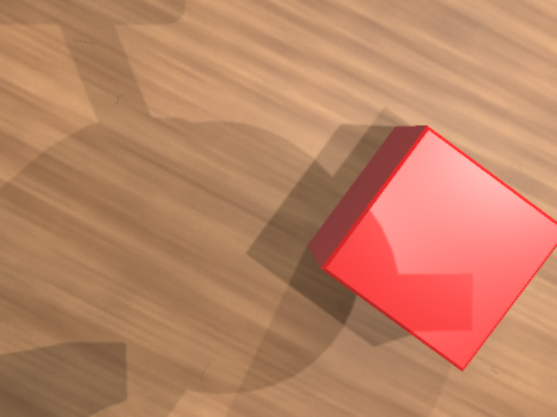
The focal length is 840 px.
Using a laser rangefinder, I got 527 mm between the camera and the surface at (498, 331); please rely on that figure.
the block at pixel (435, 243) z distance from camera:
429 mm
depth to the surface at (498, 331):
527 mm
